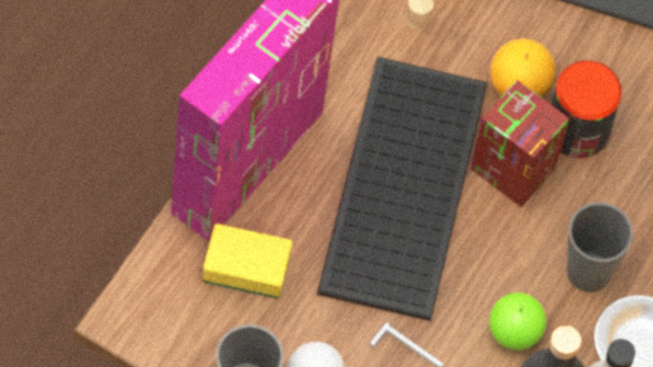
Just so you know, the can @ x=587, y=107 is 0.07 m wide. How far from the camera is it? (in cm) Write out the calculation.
True size = 7.0 cm (given)
Opposite edges: (553, 100), (614, 118)
Apparent size = √((614 − 553)² + (118 − 100)²) = 64 px
Focal length ≈ 4120 px
Depth = focal length × true size ÷ apparent size = 4120 × 7.0 ÷ 64 = 450.6 cm
